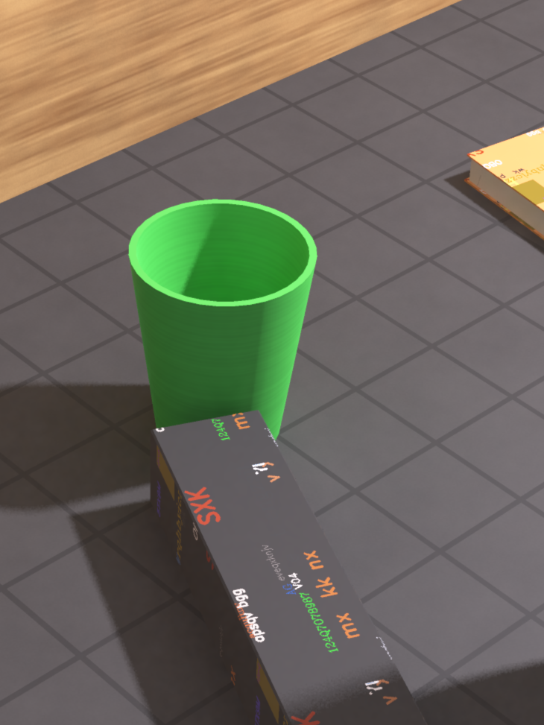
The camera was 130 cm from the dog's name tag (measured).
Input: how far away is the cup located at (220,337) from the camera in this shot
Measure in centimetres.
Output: 86.3
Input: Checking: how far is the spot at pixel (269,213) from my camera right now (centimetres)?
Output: 90.6
